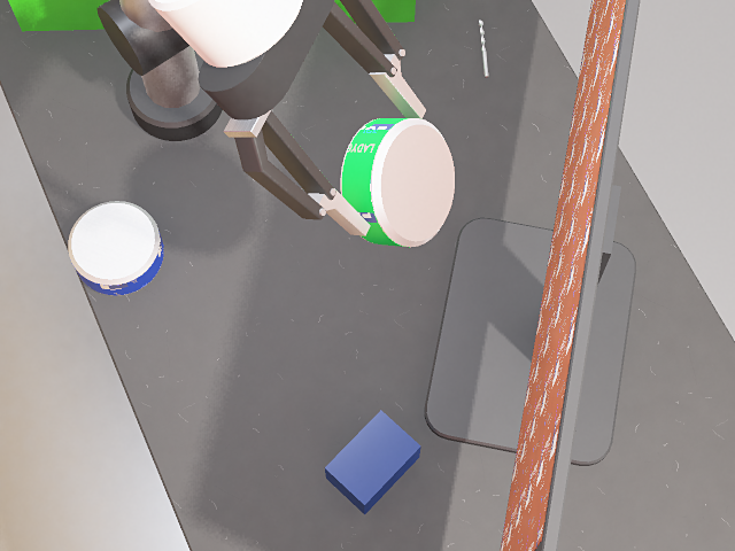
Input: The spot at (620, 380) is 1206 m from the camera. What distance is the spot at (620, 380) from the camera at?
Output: It looks closer to 1206 millimeters, so I'd double-check that 1206 m.
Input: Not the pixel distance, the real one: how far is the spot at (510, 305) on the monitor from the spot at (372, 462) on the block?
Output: I'd say 203 millimeters.
